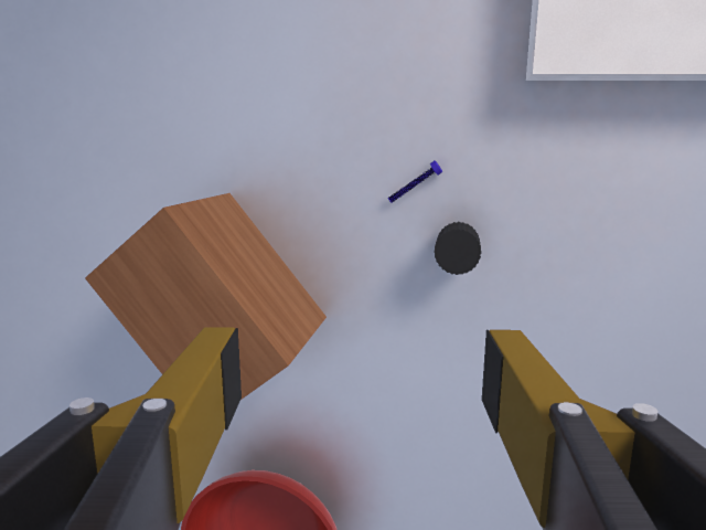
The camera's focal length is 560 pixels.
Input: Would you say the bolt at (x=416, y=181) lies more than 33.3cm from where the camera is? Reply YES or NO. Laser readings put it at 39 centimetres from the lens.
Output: YES
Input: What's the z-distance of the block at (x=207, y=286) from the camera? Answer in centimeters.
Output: 33.7cm
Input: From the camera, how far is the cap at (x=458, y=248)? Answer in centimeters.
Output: 36.6cm
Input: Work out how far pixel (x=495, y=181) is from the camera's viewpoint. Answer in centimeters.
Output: 38.7cm
